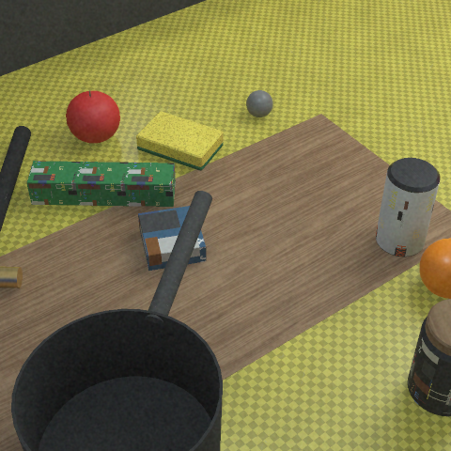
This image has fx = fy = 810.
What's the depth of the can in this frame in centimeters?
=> The can sits 100.5 cm from the camera.
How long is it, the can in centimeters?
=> Along its longest axis, the can measures 13.1 cm.
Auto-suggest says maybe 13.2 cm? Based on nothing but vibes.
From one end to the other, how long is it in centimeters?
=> The longest visible dimension of the can is 13.1 cm.
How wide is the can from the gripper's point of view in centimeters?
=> The width of the can is 6.5 cm.
